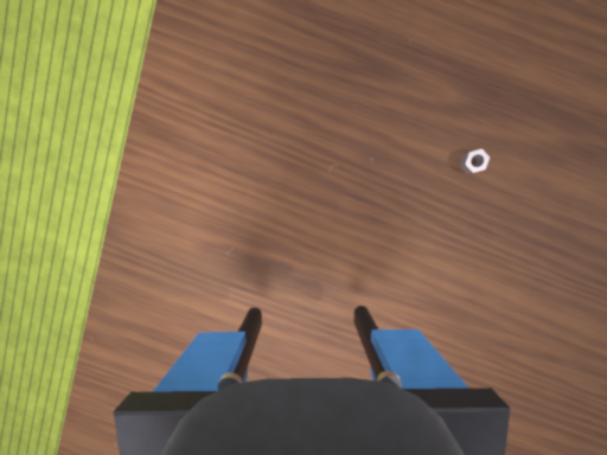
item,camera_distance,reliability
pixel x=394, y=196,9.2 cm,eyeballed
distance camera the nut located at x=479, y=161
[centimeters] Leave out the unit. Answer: 10.8
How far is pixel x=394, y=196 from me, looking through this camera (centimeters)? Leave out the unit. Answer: 11.4
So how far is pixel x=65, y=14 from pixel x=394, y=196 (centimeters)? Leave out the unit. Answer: 153.6
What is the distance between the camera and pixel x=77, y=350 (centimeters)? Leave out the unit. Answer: 114.5
